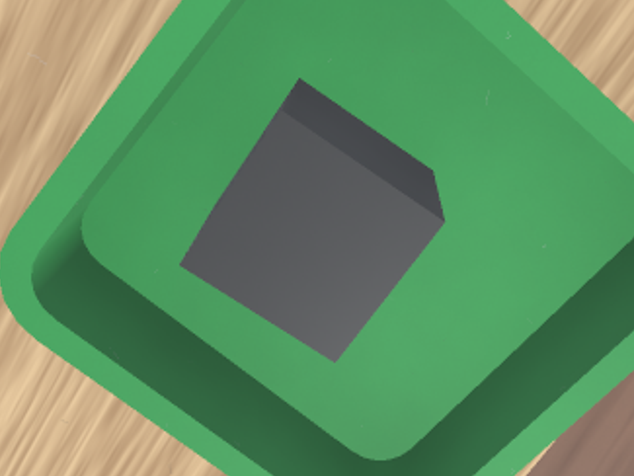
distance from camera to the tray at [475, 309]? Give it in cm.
23.6
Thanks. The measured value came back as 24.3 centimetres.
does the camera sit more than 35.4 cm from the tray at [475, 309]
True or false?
False
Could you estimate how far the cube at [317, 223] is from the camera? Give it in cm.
19.1
